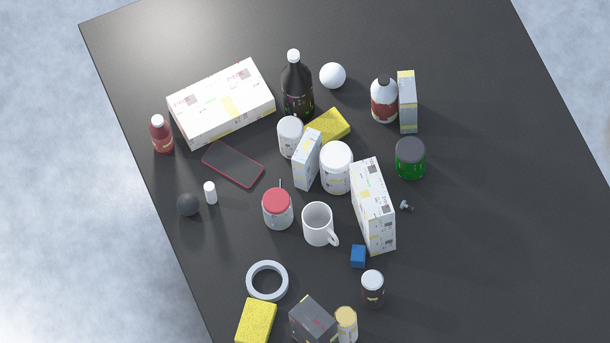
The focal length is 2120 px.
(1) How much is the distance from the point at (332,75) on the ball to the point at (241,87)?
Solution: around 0.8 ft
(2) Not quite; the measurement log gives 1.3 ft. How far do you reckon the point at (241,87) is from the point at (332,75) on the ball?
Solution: 1.3 ft
